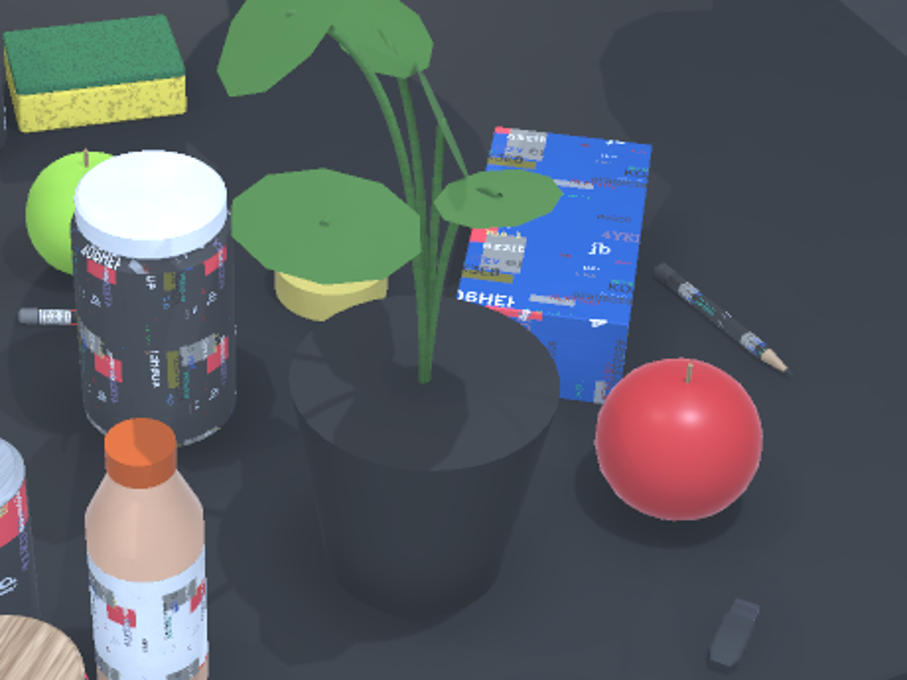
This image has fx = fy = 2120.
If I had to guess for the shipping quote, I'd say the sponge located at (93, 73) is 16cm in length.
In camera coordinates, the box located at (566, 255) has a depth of 113.6cm.
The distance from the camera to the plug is 99.4cm.
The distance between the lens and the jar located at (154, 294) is 102.2cm.
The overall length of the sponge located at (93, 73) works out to 10.6cm.
